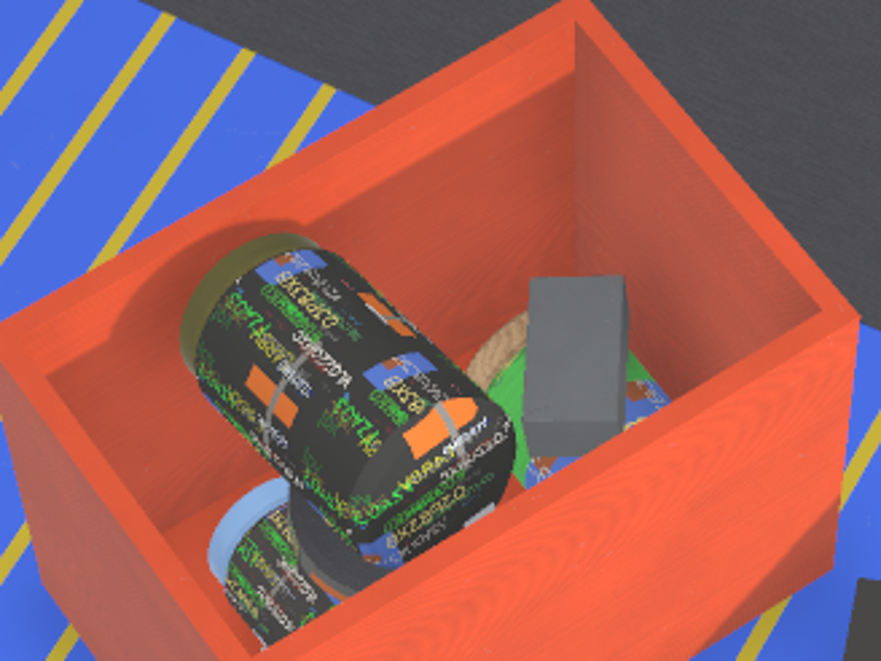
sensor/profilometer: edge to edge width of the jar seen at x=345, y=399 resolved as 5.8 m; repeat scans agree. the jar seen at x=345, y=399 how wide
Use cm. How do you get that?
5.8 m can't be right, so I'll go by the picture.
Depth ≈ 170.4 cm
Endpoints: (273, 467), (414, 326)
Size in pixels = √((414 − 273)² + (467 − 326)²) = 199 px
Focal length ≈ 4160 px
Real size = depth × size in pixels ÷ focal length = 170.4 × 199 ÷ 4160 = 8.2 cm
